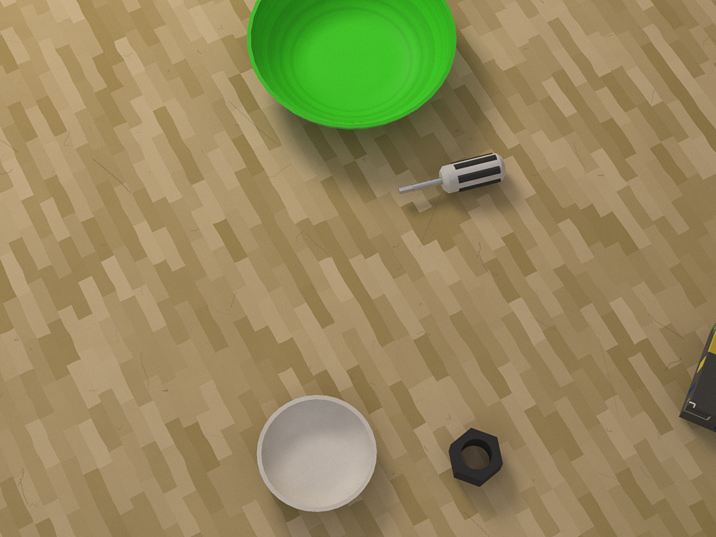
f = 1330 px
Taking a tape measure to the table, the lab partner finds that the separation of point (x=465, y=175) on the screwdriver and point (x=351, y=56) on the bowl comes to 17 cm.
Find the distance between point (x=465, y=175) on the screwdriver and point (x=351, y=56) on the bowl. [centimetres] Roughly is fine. The stated value is 17 cm.
